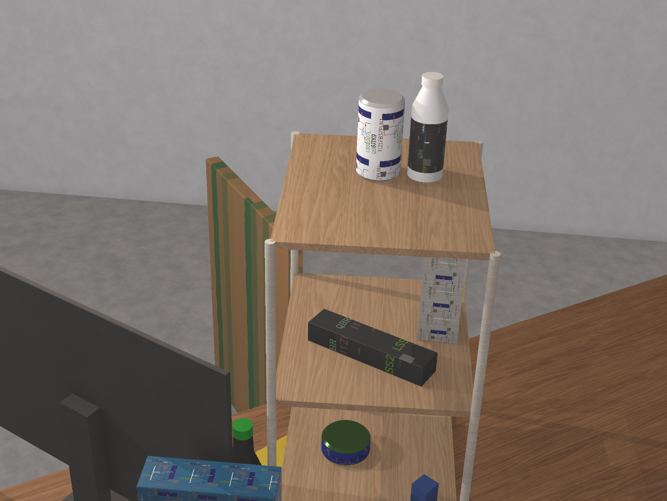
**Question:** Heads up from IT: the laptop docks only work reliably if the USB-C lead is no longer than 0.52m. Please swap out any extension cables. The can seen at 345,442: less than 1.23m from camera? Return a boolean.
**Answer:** False

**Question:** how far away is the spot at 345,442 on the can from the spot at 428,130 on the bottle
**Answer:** 0.59m

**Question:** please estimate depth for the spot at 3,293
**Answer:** 1.43m

